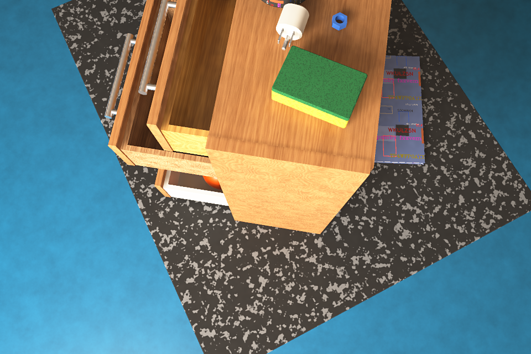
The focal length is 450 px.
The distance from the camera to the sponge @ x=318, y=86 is 47.4 cm.
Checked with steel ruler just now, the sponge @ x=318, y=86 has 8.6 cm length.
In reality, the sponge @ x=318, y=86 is 6 cm wide.
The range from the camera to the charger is 49.3 cm.
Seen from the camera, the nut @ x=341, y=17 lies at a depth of 52 cm.
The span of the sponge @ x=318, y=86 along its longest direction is 8.6 cm.
